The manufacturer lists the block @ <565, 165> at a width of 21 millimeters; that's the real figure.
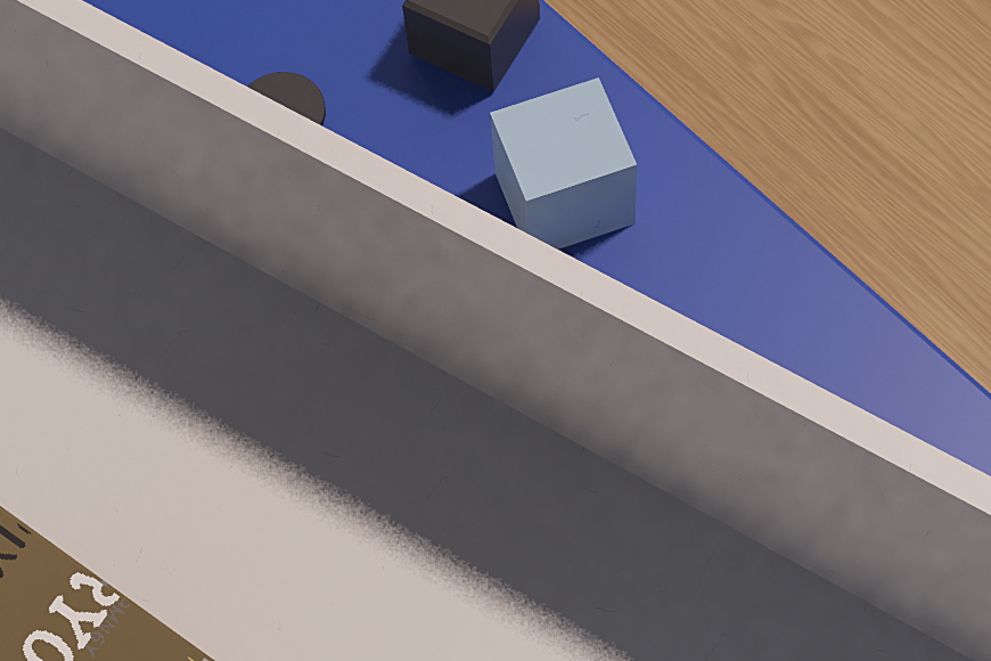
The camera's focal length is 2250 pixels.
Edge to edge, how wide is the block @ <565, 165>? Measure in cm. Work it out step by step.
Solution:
Real span = 2.1 cm (as stated)
Answer: 2.1 cm
